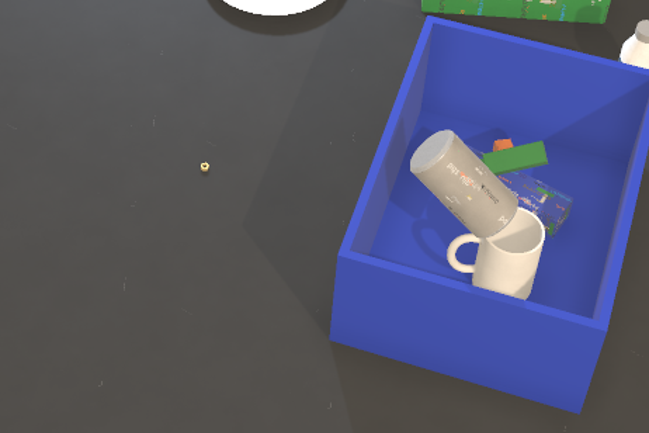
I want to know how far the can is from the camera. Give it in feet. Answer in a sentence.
Along the camera's viewing axis, the can is 5.9 feet out.
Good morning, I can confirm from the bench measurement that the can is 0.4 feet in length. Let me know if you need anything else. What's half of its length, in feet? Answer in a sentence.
Going by the figure you gave, it's 0.2 feet.
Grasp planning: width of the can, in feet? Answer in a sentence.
For the can, the width is 0.2 feet.
